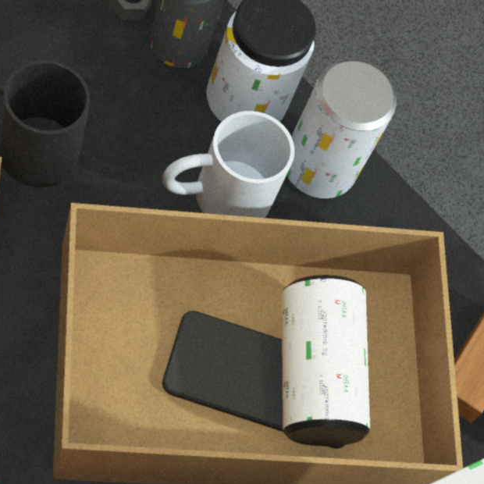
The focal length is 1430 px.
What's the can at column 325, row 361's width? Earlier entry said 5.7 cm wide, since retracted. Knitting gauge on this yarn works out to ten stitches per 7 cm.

6.4 cm.

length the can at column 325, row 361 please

13.3 cm.

